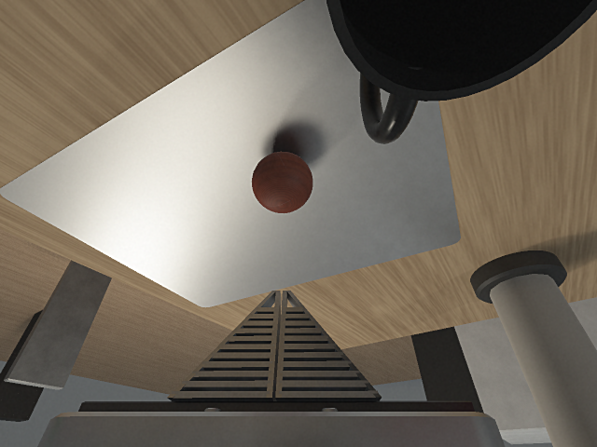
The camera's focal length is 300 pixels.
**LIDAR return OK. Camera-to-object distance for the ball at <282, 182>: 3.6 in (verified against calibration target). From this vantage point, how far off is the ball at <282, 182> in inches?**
3.6 in

